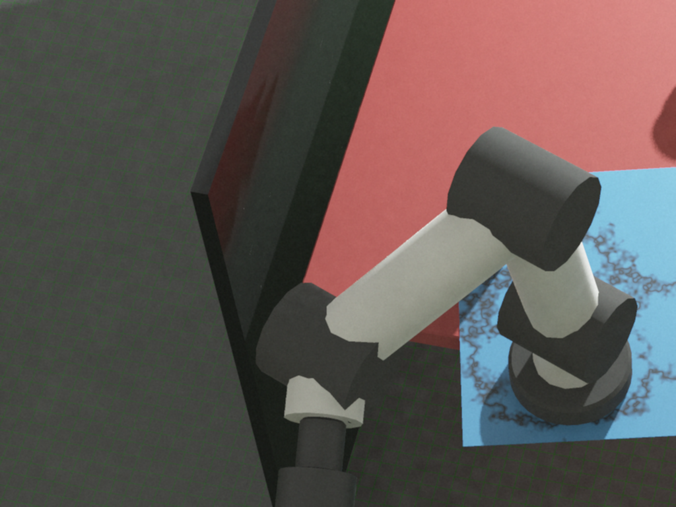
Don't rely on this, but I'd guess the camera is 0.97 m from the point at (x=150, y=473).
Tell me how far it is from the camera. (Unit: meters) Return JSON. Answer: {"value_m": 3.87}
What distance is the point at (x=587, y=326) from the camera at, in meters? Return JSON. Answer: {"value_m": 2.87}
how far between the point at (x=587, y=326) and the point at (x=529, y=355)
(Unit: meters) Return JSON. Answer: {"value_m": 0.15}
